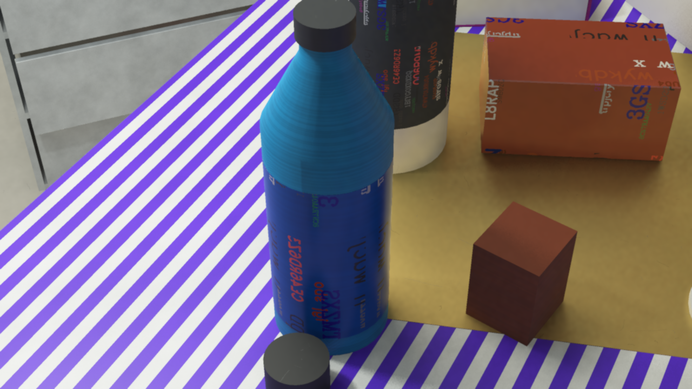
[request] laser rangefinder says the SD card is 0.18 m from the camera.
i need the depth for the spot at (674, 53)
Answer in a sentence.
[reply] I'd estimate 0.834 m.
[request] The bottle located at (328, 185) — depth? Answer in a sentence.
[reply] I'd estimate 0.515 m.
